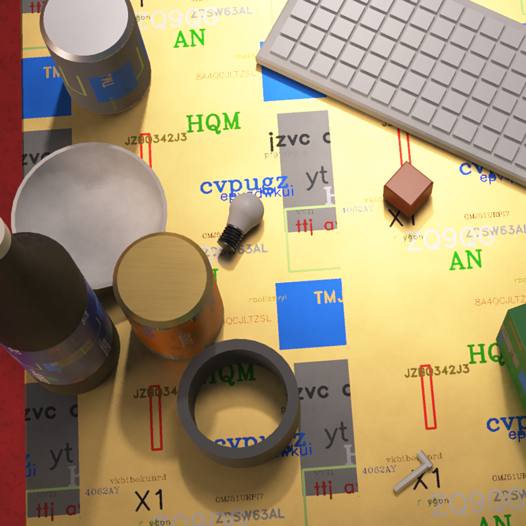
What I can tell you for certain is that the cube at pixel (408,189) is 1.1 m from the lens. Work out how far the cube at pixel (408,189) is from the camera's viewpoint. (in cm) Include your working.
Distance from the camera ≈ 110.0 cm (as stated)
There's nothing to calculate: the depth is 110.0 cm.
